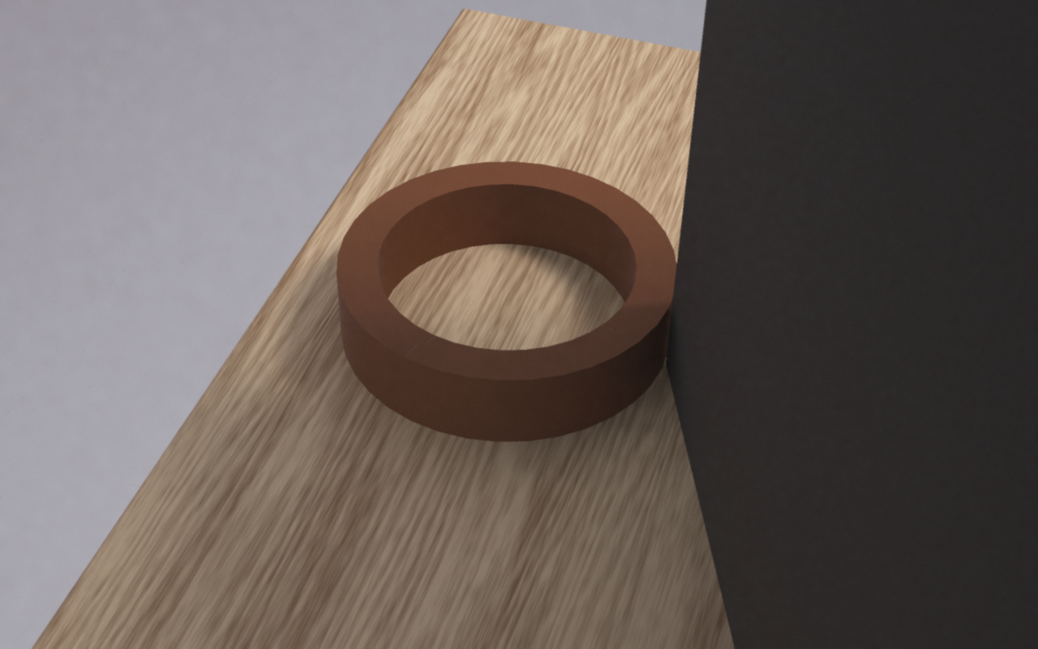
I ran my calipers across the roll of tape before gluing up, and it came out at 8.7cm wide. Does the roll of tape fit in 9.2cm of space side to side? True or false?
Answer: True.
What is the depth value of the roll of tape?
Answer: 38.9cm.
